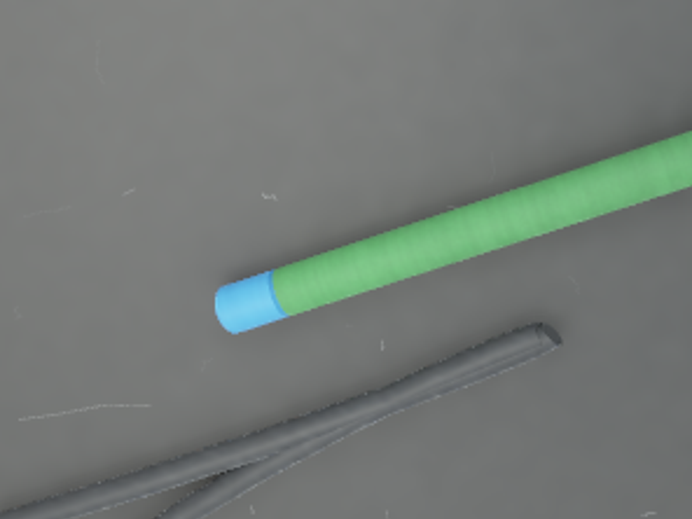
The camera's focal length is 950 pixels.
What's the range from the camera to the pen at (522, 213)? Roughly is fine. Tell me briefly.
It's roughly 7 inches from the lens.

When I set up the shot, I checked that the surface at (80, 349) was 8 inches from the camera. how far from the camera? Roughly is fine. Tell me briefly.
According to the information above, 8 inches.

